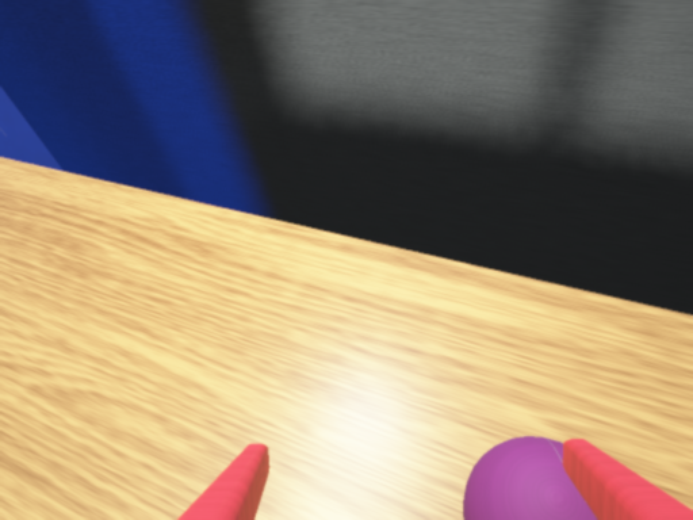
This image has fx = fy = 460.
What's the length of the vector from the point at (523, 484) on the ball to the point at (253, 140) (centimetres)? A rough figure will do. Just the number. 64
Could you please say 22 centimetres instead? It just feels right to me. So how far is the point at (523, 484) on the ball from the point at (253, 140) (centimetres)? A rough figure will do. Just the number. 64
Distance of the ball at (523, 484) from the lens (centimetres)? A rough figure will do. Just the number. 16
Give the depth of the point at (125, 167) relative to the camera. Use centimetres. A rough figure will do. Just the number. 91
